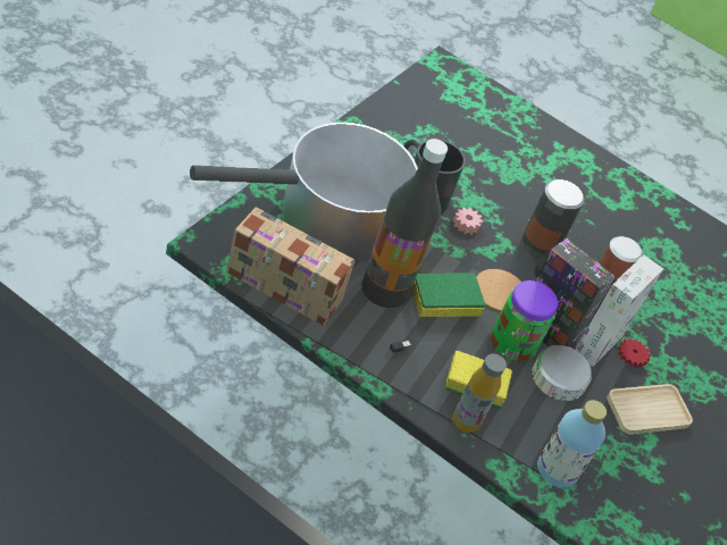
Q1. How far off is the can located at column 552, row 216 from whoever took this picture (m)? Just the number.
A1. 1.88

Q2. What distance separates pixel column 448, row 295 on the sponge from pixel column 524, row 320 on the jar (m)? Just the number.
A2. 0.14

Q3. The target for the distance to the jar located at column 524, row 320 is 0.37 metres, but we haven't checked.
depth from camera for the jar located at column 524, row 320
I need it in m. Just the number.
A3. 1.71

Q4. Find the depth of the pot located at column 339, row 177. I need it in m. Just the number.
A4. 1.96

